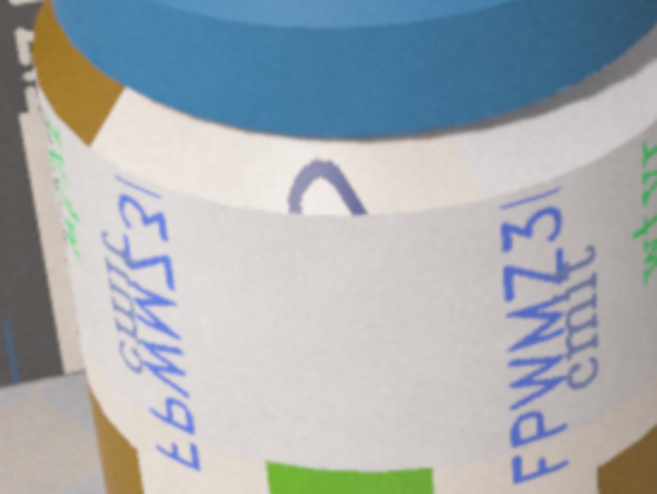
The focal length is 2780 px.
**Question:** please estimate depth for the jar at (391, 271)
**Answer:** Approx. 253 mm

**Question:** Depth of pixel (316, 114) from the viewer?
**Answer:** Approx. 247 mm

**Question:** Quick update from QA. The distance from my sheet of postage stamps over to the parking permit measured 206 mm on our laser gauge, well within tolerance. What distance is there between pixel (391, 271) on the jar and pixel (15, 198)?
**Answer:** Approx. 112 mm

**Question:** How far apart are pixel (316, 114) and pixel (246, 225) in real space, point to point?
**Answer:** Approx. 13 mm

